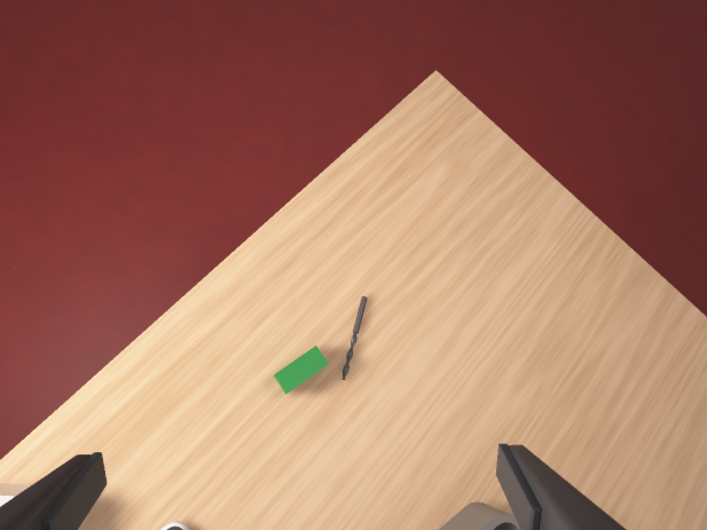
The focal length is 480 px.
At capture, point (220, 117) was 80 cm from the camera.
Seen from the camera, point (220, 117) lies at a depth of 80 cm.
